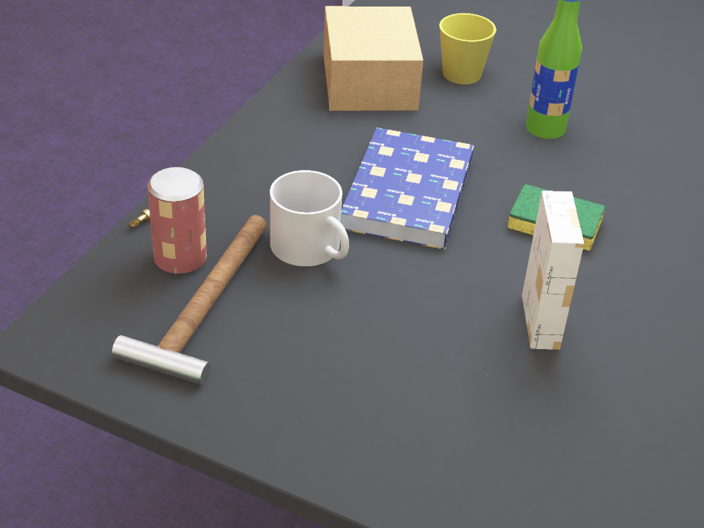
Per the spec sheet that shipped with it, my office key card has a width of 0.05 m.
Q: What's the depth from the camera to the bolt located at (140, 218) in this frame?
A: 1.49 m.
